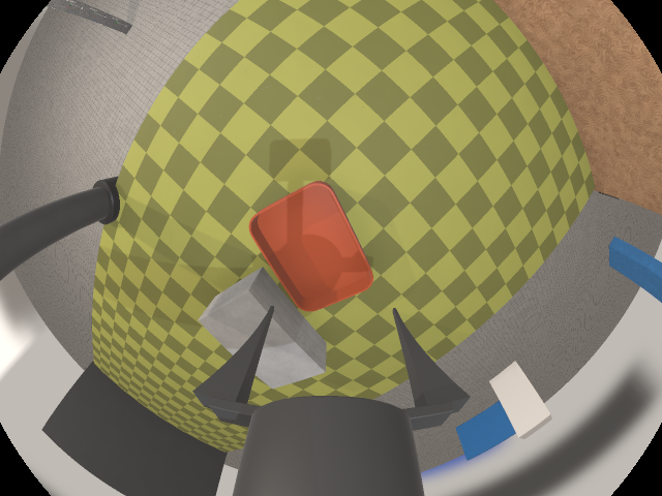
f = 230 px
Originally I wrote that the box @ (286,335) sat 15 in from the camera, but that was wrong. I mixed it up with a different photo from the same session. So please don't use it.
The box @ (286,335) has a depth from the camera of 12.2 in.
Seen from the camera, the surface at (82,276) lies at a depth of 44.4 in.
